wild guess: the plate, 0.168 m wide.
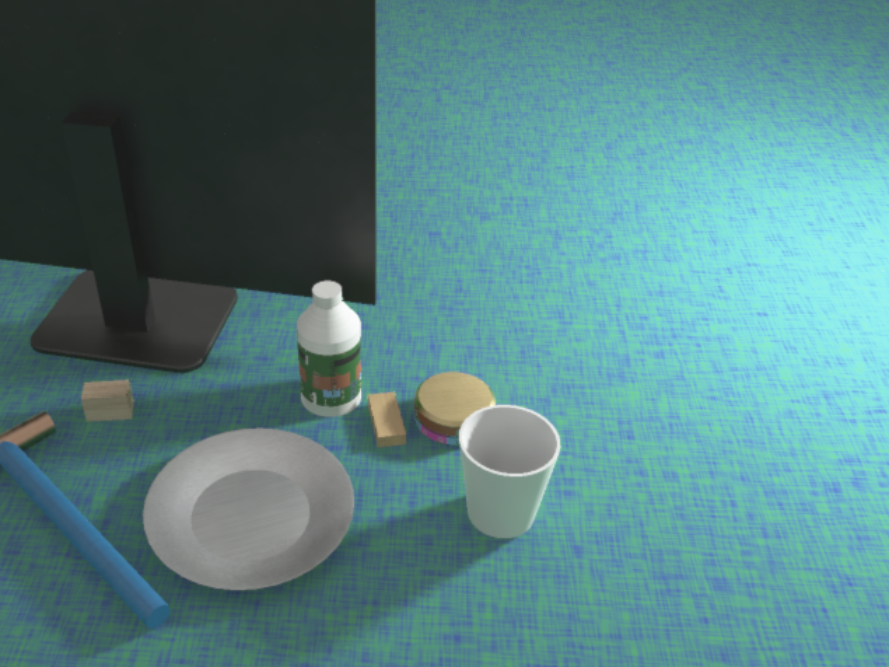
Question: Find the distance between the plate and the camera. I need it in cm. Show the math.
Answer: Actual size ≈ 20.0 cm
Endpoints: (144, 509), (353, 509)
Size in the image = 353 - 144 = 209 px
Focal length ≈ 970 px
Depth = focal length × actual size / size in the image = 970 × 20.0 / 209 = 92.8 cm
